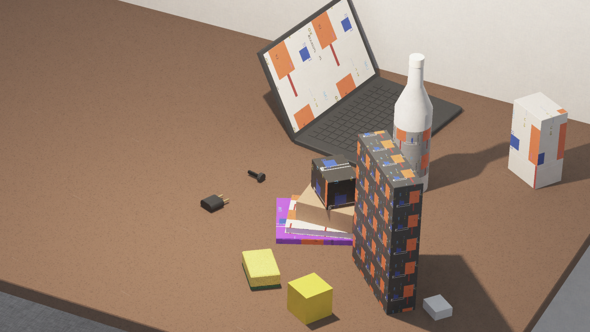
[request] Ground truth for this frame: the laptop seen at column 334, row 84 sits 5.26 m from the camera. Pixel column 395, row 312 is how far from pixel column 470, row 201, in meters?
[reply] Straight line: 0.42 m.
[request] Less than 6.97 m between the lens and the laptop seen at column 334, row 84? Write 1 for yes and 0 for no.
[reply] 1
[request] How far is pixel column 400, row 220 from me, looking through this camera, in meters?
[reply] The camera is 4.54 m from pixel column 400, row 220.
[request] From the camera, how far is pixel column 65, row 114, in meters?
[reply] The camera is 5.23 m from pixel column 65, row 114.
